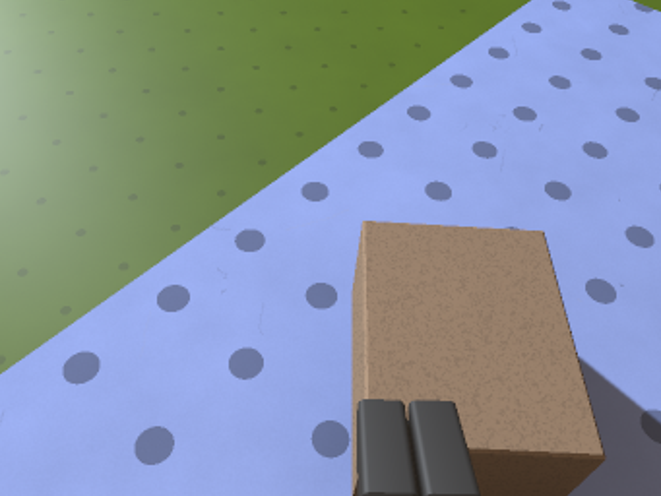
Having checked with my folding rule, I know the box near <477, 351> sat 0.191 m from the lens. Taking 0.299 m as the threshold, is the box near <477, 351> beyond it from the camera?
No.
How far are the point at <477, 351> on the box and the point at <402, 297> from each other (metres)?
Straight line: 0.029 m.
